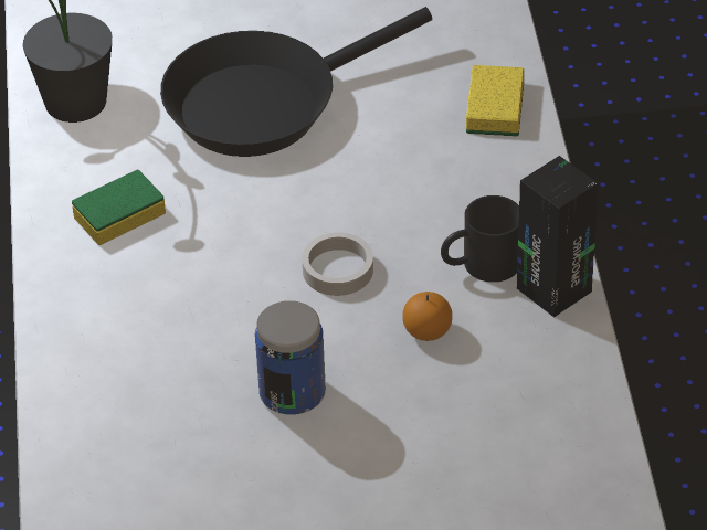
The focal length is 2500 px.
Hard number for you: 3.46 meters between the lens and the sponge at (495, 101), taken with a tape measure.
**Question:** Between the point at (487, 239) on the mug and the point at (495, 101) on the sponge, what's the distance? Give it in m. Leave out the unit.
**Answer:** 0.32

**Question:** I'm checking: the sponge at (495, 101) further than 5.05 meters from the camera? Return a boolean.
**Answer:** false

